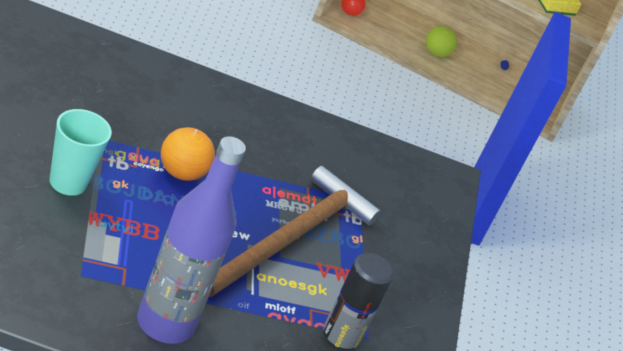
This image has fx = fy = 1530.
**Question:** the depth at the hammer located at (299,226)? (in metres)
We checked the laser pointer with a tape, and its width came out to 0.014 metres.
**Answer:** 2.11 metres.

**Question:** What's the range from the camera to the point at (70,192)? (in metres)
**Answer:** 2.04 metres.

